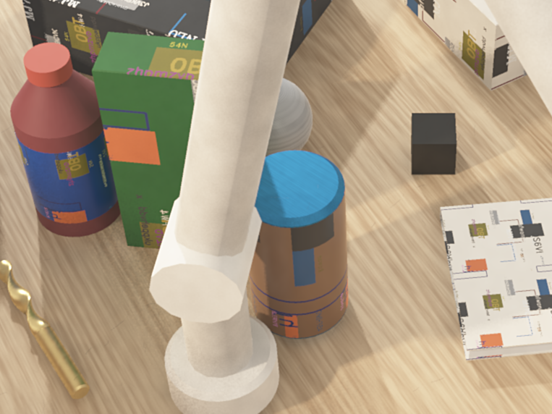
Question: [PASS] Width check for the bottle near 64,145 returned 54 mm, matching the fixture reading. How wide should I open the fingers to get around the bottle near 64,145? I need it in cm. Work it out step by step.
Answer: Physical span ≈ 5.4 cm (from the question)
Answer: 5.4 cm
